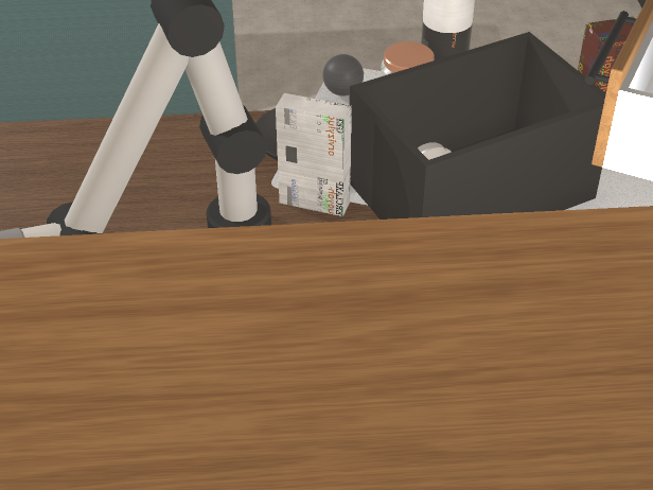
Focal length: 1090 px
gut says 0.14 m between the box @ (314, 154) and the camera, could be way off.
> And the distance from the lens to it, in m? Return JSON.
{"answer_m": 1.5}
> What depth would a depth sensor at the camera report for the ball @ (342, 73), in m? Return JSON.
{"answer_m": 1.73}
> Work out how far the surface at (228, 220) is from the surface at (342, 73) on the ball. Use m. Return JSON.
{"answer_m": 0.37}
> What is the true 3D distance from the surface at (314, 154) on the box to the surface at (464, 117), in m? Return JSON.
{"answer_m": 0.27}
